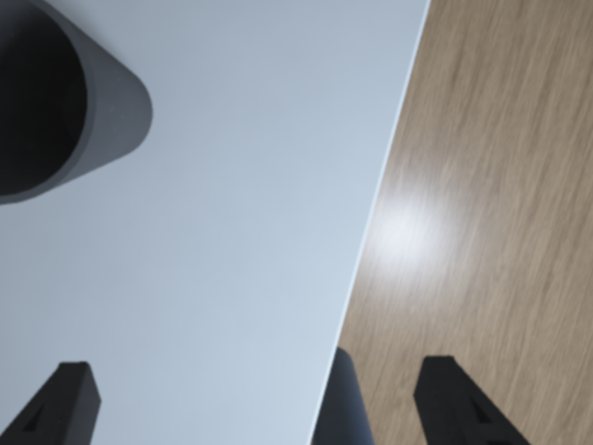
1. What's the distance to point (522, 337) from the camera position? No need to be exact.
98cm
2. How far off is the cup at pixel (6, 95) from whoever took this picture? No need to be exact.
22cm
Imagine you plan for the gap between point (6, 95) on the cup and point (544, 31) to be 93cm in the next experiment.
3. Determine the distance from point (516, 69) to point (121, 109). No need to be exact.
86cm
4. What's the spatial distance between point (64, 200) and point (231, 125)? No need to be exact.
10cm
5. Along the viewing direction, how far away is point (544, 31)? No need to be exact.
89cm
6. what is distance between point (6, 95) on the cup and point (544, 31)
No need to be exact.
91cm
